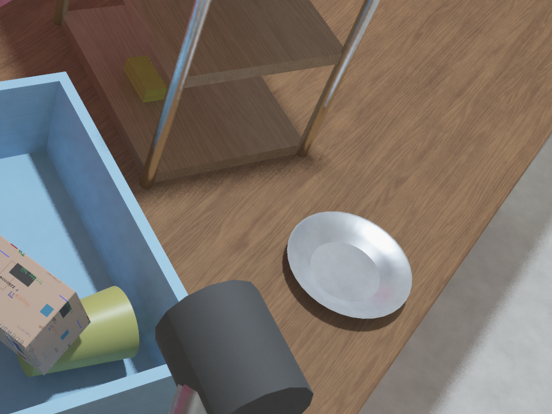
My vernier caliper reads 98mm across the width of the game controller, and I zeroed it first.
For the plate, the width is 159mm.
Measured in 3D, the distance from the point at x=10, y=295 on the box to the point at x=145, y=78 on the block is 466mm.
